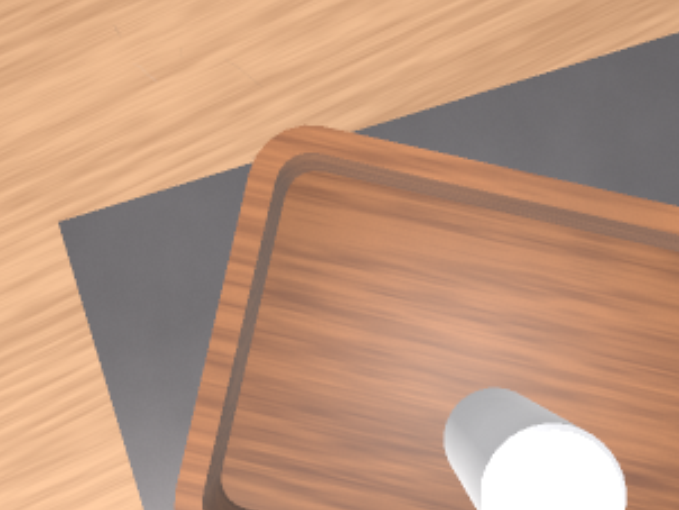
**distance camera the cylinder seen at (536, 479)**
around 18.6 centimetres

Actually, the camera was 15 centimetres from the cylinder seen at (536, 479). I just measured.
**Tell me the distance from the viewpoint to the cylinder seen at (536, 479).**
15 centimetres

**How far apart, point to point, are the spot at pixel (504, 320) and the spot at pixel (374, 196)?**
around 4.4 centimetres

